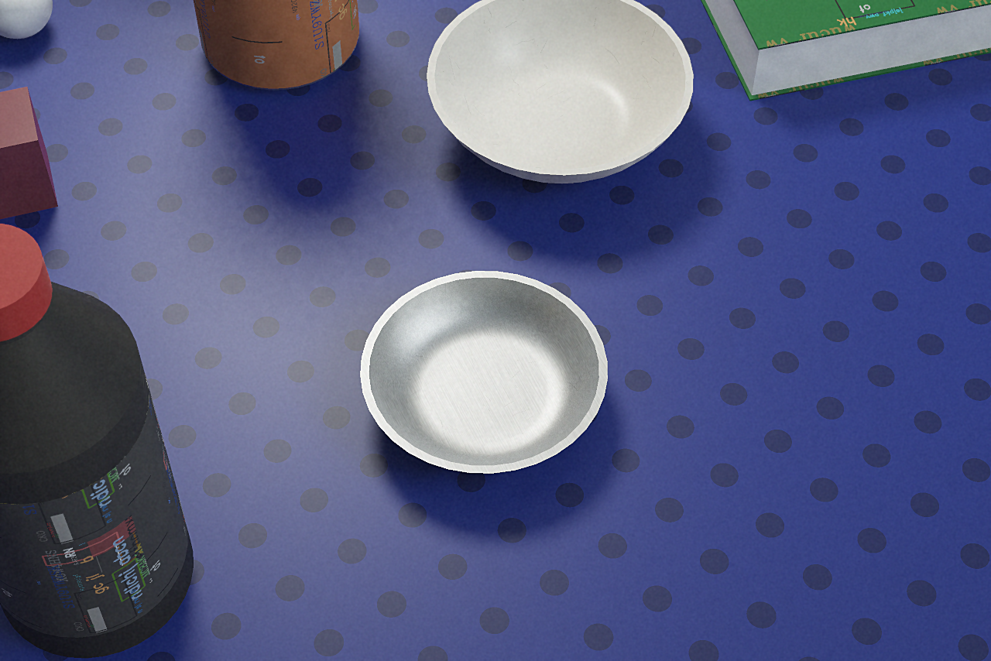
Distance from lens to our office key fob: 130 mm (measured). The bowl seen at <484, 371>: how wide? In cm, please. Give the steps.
Depth: about 62.3 cm
Endpoints: (361, 372), (607, 372)
Size in pixels = 607 - 361 = 246 px
Focal length: about 1780 px
Real size = depth * size in pixels / focal length = 62.3 * 246 / 1780 = 8.6 cm
